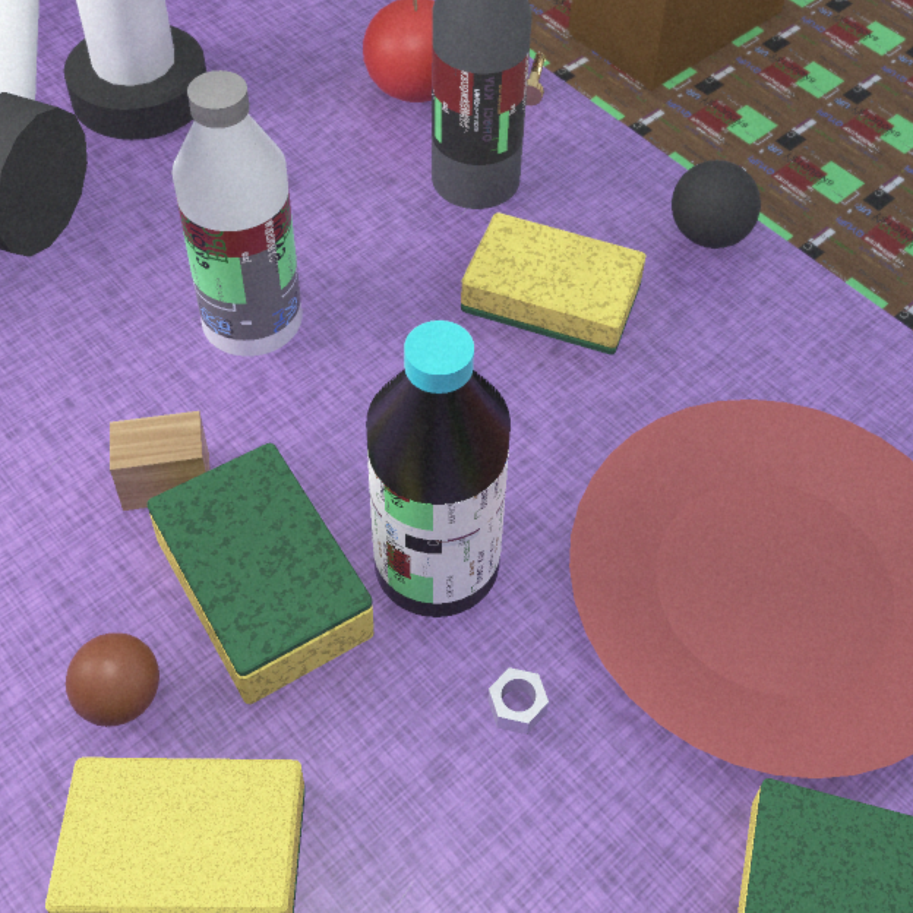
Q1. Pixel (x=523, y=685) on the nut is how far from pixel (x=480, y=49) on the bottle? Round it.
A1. 0.36 metres

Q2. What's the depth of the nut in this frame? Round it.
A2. 0.66 metres

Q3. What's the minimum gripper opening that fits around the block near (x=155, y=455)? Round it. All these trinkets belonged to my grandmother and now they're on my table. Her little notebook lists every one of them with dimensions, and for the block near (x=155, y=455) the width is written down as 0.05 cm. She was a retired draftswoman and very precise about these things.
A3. That 0.05 cm doesn't fit this picture. I'd estimate 0.05 metres.

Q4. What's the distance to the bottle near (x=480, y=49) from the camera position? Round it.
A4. 0.78 metres

